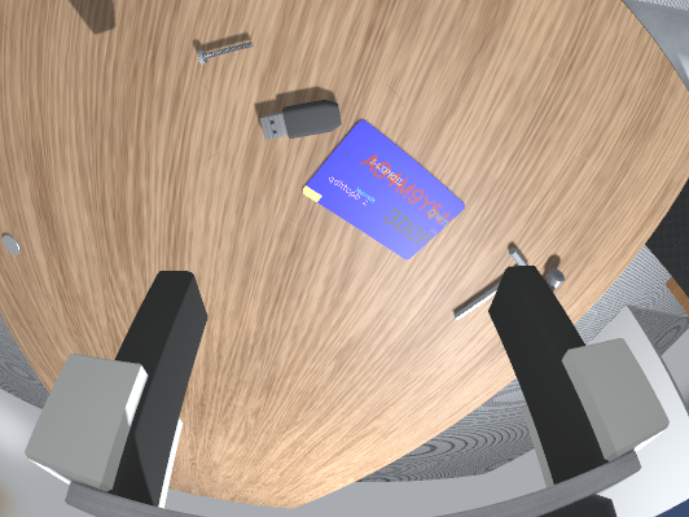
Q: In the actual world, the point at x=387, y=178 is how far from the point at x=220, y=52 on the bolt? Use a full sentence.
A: The vector from the point at x=220, y=52 on the bolt to the point at x=387, y=178 has a length of 11 cm.
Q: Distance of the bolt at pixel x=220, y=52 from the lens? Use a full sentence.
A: The bolt at pixel x=220, y=52 has a depth from the camera of 12.8 cm.
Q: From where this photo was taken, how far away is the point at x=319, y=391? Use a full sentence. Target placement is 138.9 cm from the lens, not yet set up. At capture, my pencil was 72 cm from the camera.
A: The range from the camera to the point at x=319, y=391 is 33.6 cm.
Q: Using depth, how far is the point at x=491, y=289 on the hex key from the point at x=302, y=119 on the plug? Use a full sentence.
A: The Euclidean distance from the point at x=491, y=289 on the hex key to the point at x=302, y=119 on the plug measures 18.6 cm.
